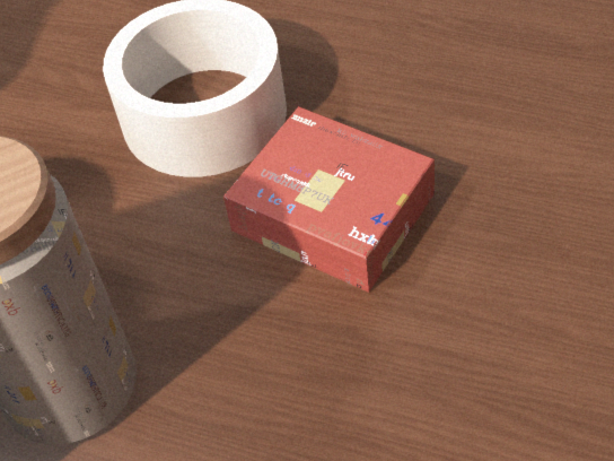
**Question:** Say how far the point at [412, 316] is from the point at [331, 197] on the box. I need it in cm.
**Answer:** 7.3 centimetres

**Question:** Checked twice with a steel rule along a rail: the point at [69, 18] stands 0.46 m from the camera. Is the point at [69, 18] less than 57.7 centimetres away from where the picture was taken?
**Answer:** yes

